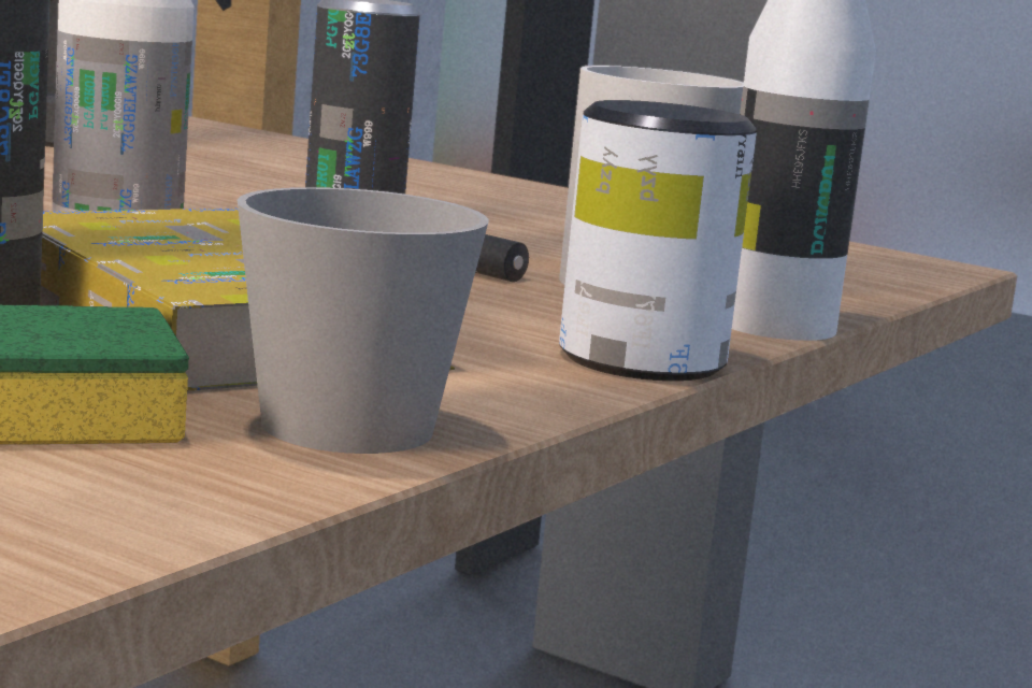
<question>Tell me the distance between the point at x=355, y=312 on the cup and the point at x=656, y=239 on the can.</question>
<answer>7 inches.</answer>
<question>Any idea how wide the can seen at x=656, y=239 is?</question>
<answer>3 inches.</answer>
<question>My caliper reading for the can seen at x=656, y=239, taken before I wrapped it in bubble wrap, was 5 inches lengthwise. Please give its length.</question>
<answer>5 inches.</answer>
